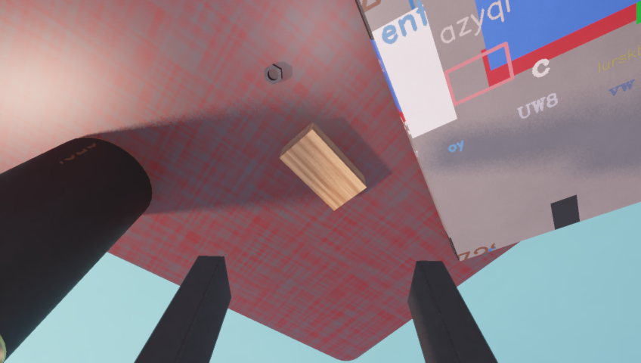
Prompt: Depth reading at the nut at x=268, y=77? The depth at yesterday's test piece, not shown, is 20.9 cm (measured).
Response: 17.5 cm

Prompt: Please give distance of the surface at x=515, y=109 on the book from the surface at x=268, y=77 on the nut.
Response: 14.5 cm

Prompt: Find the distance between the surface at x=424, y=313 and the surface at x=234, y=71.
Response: 15.9 cm

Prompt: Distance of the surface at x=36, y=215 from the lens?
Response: 13.6 cm

